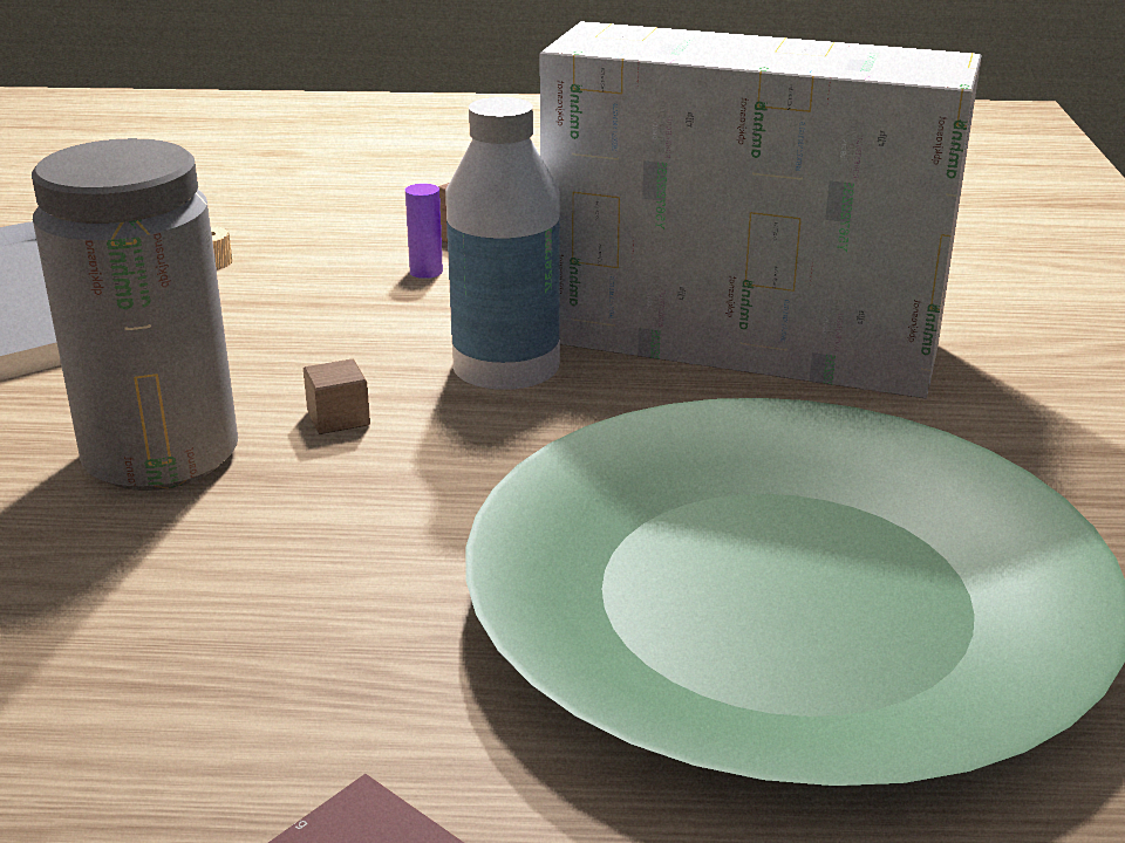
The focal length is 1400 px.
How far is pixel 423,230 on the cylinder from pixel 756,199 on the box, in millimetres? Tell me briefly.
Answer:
About 218mm.
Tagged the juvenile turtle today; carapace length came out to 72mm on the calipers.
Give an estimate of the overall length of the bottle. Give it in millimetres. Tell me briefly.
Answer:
I make the bottle about 141mm.
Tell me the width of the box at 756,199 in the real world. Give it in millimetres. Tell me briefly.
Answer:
About 197mm.
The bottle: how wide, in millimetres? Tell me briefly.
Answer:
About 53mm across.
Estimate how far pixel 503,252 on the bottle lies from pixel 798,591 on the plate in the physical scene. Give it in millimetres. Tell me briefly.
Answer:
It's about 221mm.
